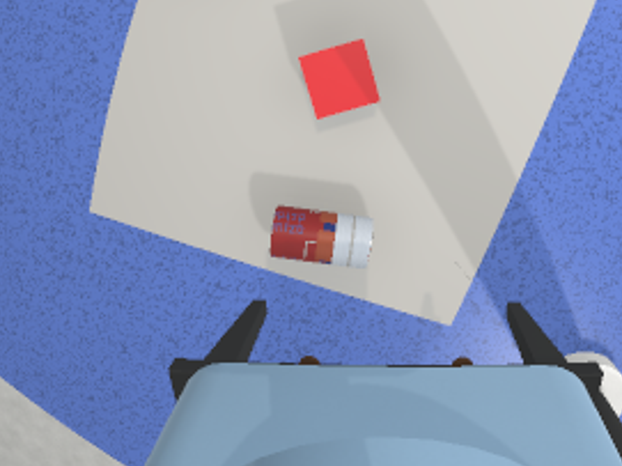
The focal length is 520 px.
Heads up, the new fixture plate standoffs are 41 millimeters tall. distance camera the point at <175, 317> The depth is 380 millimeters.
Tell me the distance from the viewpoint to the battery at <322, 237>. About 315 millimeters from the camera.
